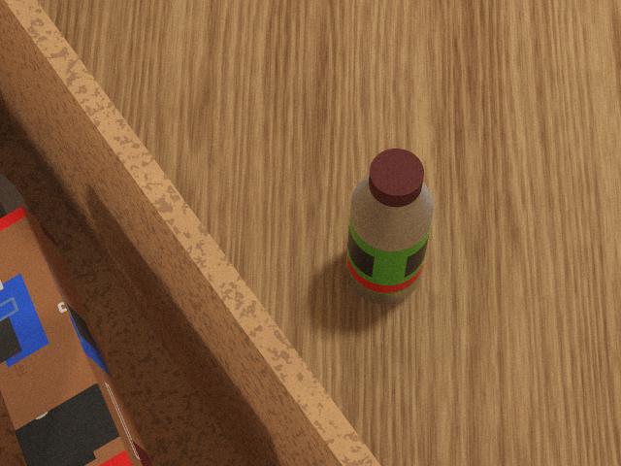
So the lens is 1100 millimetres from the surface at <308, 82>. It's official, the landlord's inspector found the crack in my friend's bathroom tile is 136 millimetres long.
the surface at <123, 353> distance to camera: 991 millimetres
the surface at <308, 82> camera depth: 1100 millimetres
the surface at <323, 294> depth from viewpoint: 1017 millimetres
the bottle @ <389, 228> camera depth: 919 millimetres
